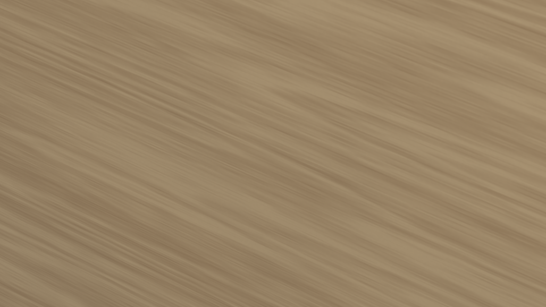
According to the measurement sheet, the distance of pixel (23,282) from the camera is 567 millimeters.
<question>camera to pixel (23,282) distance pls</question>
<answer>567 millimeters</answer>
